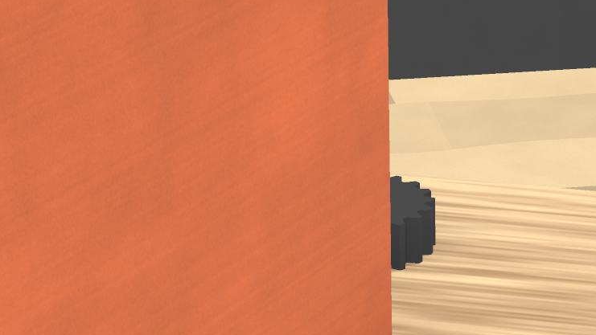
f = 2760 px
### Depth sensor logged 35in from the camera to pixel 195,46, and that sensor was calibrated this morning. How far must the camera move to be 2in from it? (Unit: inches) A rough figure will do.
Going by the figure you gave, it's 33in.

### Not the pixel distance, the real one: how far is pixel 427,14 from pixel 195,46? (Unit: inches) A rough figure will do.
I get 34in.

